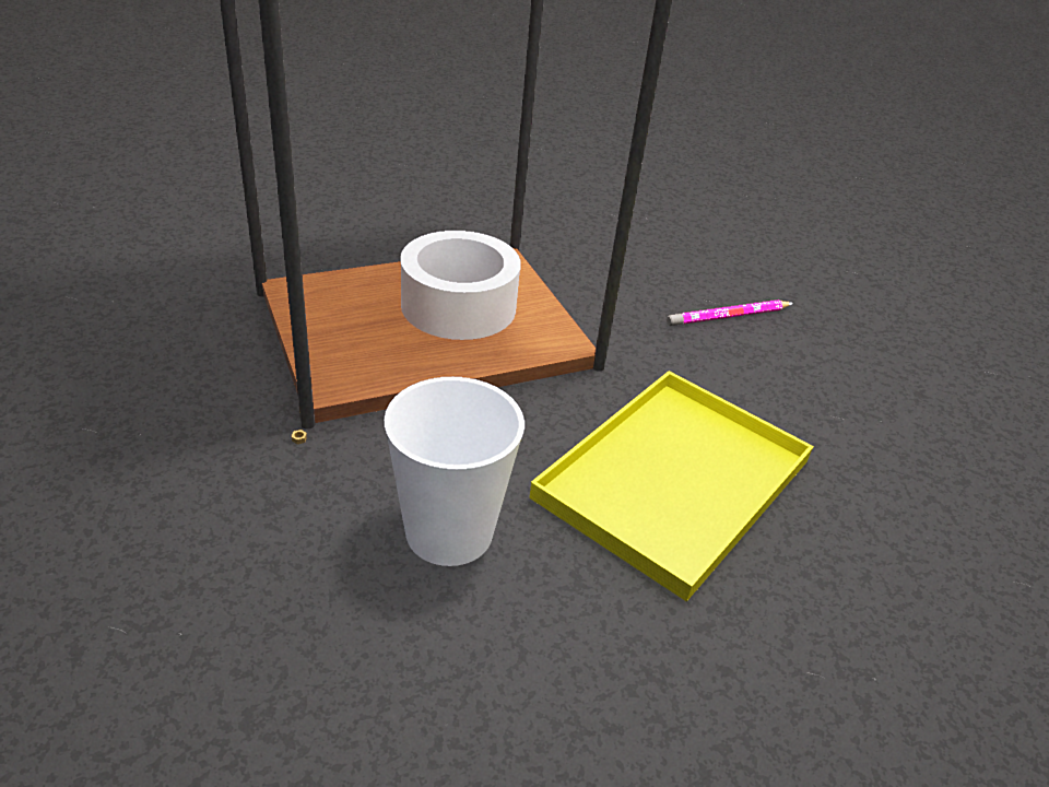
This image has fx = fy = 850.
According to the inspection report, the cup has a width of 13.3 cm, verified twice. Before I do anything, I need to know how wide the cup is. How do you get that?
Physical span ≈ 13.3 cm (given)
No estimate is needed, so the answer is 13.3 cm.
